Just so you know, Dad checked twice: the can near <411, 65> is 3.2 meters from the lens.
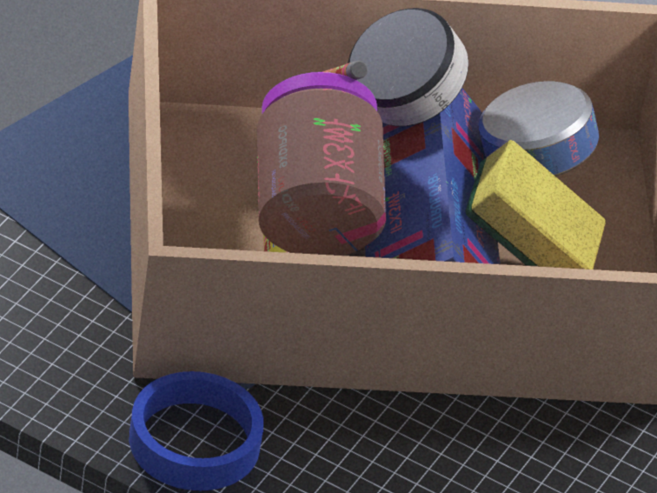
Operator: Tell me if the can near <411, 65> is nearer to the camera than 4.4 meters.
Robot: yes
